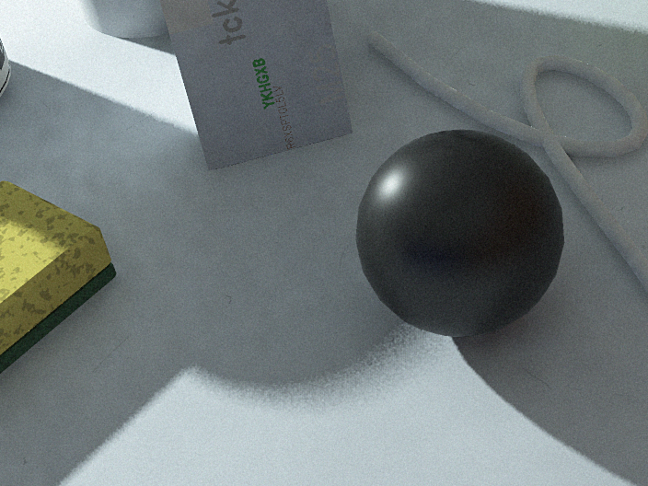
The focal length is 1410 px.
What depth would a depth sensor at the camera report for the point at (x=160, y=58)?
Approx. 62.1 centimetres

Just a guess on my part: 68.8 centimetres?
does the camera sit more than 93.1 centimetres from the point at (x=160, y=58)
No

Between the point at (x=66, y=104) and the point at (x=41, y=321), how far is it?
Approx. 14.1 centimetres

